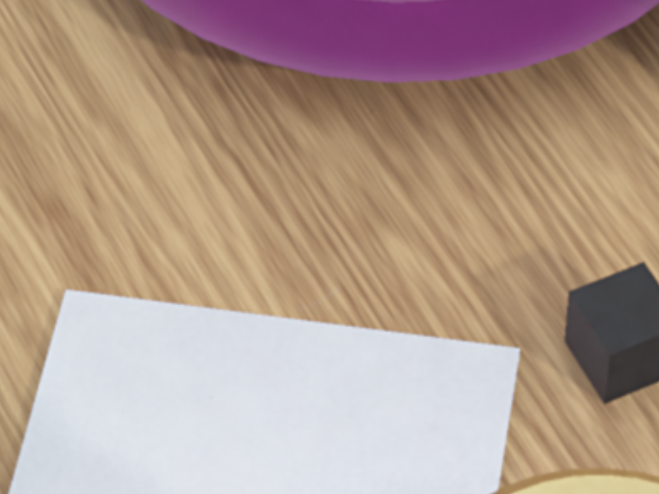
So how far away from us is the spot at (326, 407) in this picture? roughly 62.5 cm
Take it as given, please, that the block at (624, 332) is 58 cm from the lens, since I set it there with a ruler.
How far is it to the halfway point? 29 cm
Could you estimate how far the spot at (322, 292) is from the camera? roughly 60.8 cm
